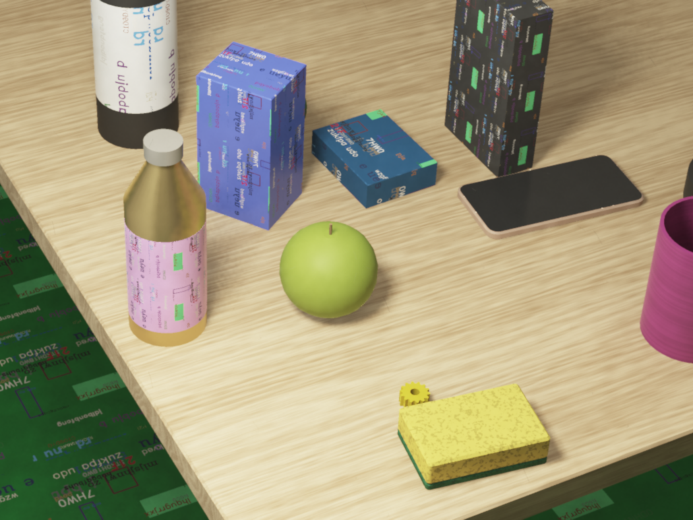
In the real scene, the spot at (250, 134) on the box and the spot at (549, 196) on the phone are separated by 0.9 feet, point to point.
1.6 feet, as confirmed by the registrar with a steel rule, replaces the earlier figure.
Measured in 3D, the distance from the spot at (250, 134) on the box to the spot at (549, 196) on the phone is 1.6 feet.
